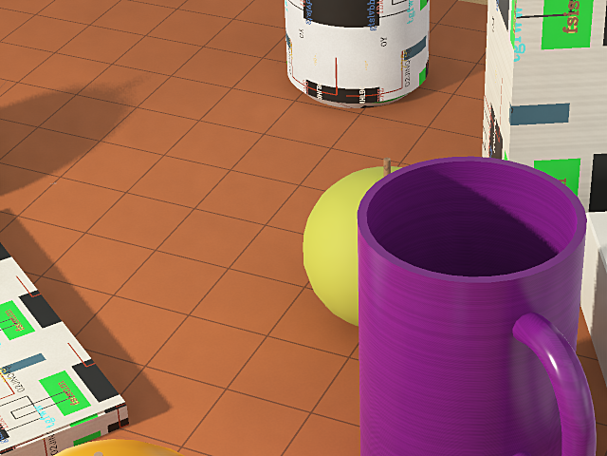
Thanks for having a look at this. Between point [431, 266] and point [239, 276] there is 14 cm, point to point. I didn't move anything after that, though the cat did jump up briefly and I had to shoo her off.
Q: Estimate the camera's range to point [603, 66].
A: That's 65.9 cm.
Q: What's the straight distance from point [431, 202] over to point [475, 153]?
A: Straight line: 22.3 cm.
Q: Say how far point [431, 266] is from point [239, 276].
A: 14 cm, as you mentioned.
